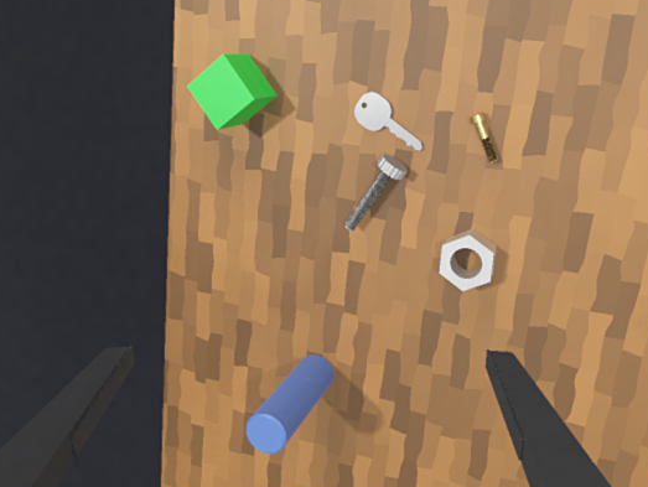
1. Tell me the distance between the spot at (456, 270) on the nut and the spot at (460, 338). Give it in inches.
roughly 2.1 inches
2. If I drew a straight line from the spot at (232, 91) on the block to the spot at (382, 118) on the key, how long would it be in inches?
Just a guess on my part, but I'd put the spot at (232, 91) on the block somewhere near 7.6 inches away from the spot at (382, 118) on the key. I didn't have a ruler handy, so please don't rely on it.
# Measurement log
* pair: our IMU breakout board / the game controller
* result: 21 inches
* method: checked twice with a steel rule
roughly 3.8 inches
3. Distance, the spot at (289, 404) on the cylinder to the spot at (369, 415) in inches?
roughly 3.4 inches
